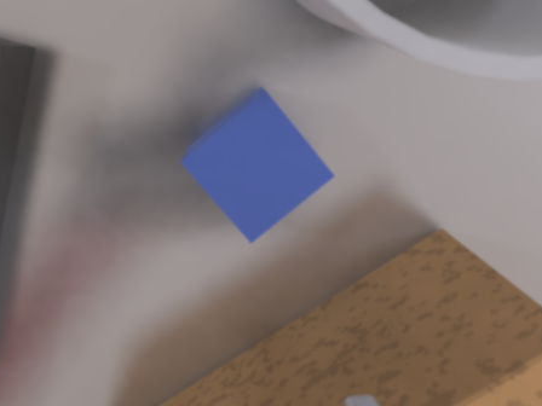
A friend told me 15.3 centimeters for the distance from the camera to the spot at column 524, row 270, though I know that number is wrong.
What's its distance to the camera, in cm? 20.6 centimeters
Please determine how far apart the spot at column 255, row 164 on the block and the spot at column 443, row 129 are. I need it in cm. 6.6 centimeters
